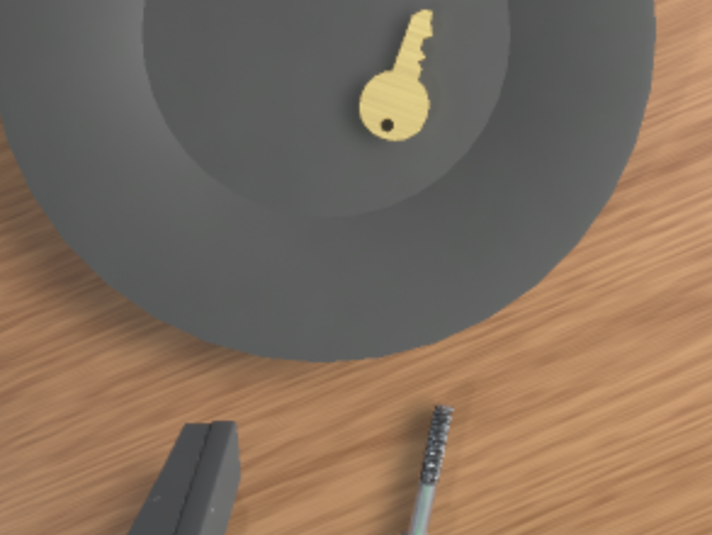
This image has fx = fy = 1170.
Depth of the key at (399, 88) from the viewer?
It's 331mm away.
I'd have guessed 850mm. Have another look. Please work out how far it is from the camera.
The key at (399, 88) sits about 331mm away.
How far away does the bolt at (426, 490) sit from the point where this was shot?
Looks like 339mm.
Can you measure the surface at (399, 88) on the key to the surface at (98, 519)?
approx 154mm
